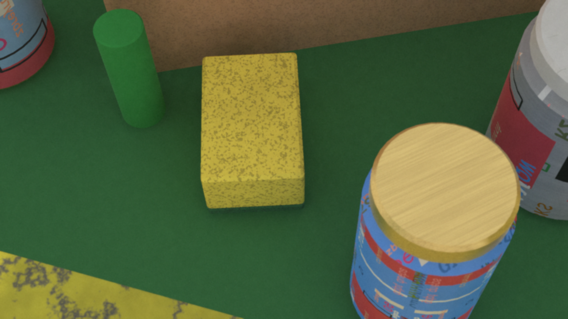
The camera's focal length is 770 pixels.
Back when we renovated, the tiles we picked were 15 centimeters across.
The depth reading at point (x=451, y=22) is 51.3 centimeters.
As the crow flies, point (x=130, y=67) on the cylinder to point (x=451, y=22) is 22 centimeters.
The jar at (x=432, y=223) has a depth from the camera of 30.5 centimeters.
